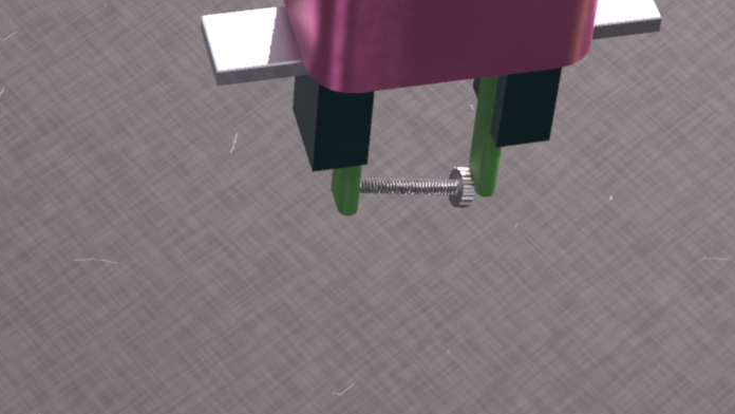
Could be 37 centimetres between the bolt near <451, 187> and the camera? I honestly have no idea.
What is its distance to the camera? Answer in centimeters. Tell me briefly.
I'd say 73 centimetres.
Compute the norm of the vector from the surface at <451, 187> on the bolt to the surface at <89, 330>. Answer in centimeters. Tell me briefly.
Approximately 41 centimetres.
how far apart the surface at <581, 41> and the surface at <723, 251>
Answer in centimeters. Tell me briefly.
I get 48 centimetres.
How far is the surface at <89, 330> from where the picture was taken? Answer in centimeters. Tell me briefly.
I'd estimate 111 centimetres.
